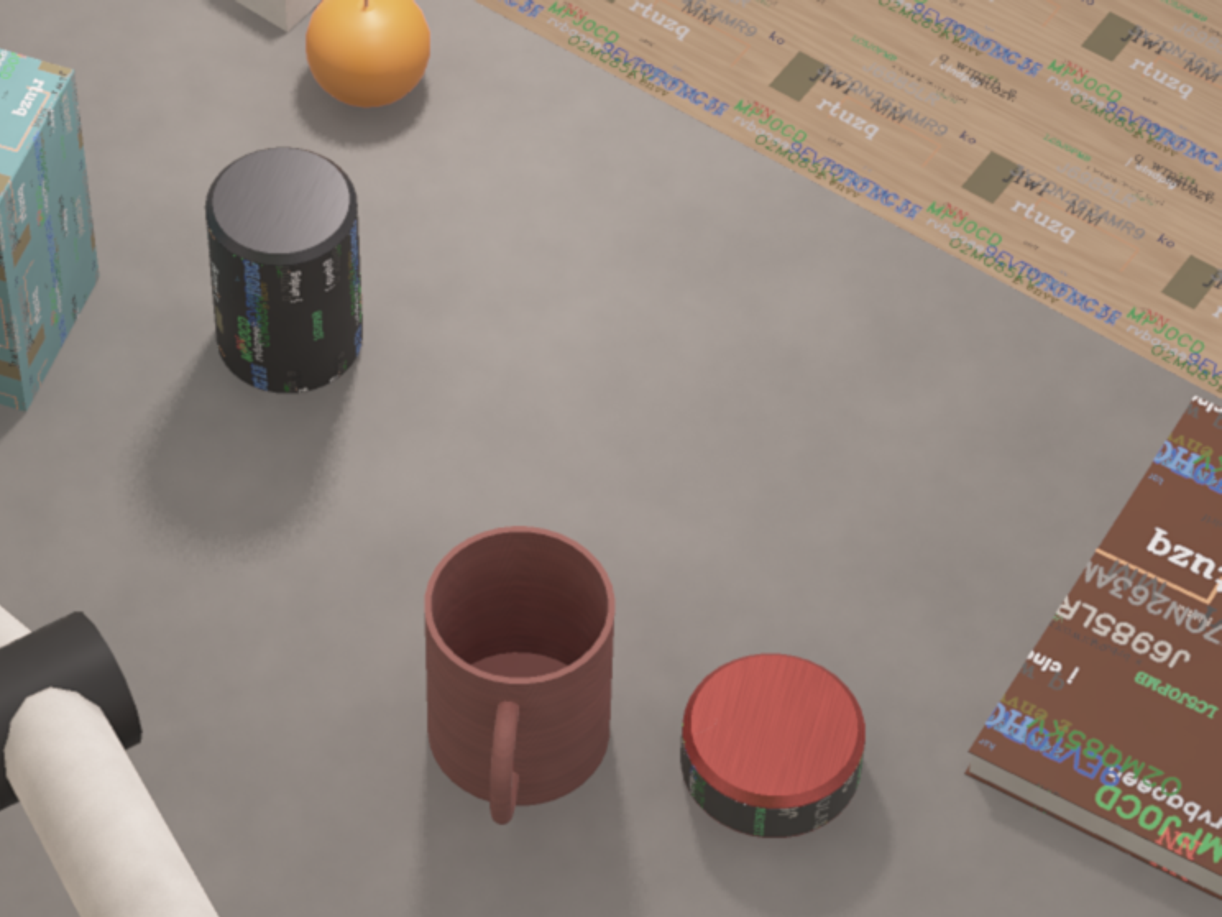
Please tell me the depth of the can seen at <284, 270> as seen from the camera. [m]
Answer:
About 2.05 metres.
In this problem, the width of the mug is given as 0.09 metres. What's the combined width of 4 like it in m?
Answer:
0.36 metres.
